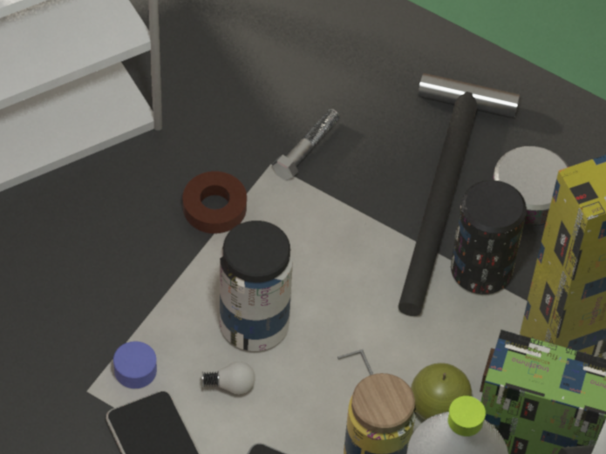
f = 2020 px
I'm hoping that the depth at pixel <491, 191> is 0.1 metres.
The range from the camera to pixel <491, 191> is 2.05 metres.
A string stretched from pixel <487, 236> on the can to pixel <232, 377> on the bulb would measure 0.29 metres.
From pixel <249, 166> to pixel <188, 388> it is 0.29 metres.
